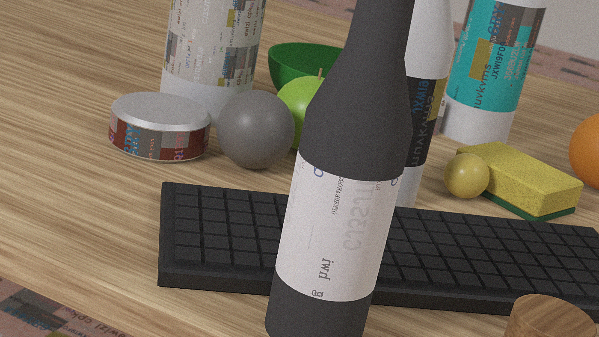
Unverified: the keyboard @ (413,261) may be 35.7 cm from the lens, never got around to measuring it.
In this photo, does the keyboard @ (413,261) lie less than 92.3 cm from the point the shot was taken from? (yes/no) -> yes
